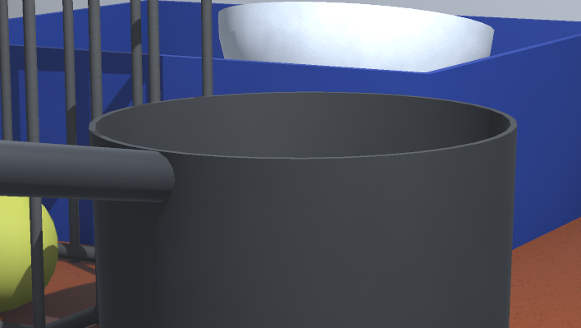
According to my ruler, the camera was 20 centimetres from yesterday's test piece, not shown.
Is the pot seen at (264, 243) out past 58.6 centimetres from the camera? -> yes
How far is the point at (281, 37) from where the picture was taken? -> 111.6 centimetres
